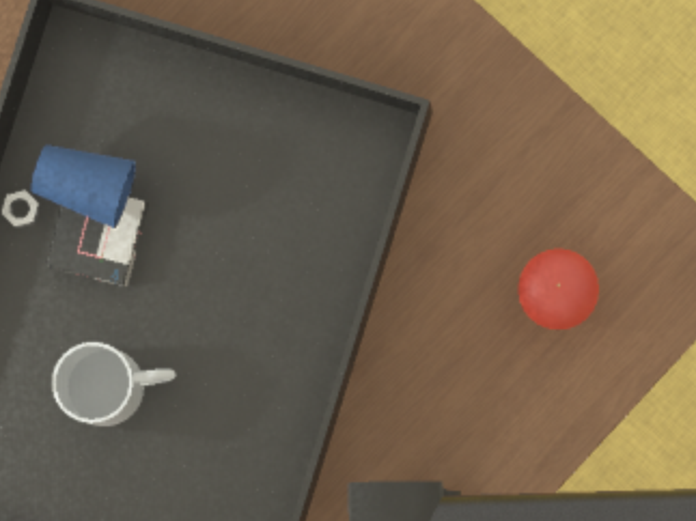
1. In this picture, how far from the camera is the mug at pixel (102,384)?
~2.83 m.
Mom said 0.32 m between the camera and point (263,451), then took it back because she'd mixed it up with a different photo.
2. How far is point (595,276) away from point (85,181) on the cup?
~0.5 m.
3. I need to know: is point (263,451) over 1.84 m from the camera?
Yes.
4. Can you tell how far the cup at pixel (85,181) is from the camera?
~2.76 m.
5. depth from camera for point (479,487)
~2.81 m.
